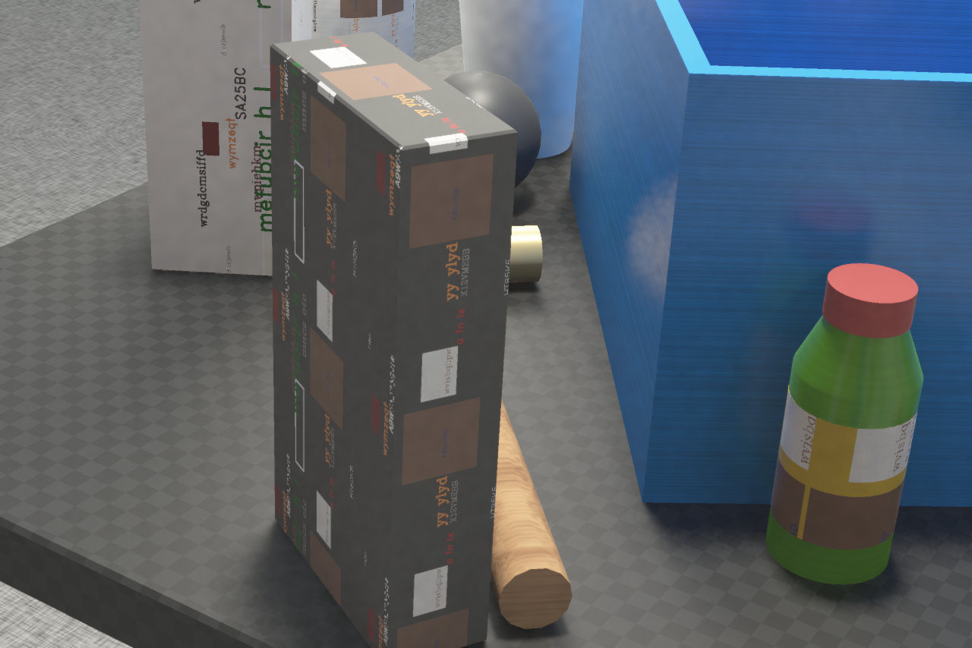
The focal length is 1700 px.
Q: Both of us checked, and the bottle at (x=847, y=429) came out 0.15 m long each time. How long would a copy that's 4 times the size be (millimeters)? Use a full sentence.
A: It works out to 600 mm.
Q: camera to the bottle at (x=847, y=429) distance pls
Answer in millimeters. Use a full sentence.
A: The bottle at (x=847, y=429) is at a depth of 750 mm.
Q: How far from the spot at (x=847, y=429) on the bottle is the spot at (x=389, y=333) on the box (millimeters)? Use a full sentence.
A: The Euclidean distance from the spot at (x=389, y=333) on the box to the spot at (x=847, y=429) on the bottle measures 226 mm.
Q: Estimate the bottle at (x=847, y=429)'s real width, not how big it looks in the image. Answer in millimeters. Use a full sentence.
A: The bottle at (x=847, y=429) measures 57 mm across.
